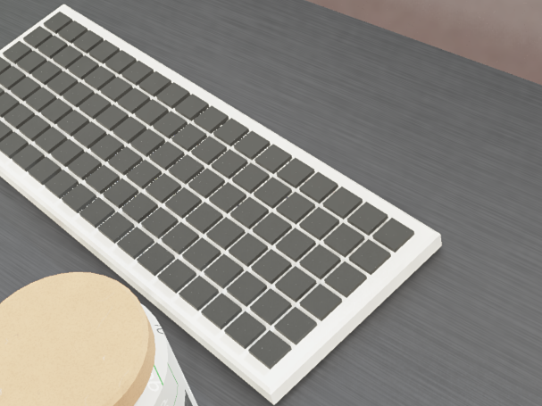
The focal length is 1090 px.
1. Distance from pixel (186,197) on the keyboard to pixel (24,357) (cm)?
Just about 20.9 cm.
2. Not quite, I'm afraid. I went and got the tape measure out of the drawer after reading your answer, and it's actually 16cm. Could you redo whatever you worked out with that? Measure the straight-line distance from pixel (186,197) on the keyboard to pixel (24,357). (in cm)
I get 16 cm.
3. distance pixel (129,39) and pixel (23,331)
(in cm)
Straight line: 27.5 cm.
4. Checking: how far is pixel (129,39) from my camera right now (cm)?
That's 59.5 cm.
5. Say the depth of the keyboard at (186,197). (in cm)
49.2 cm.
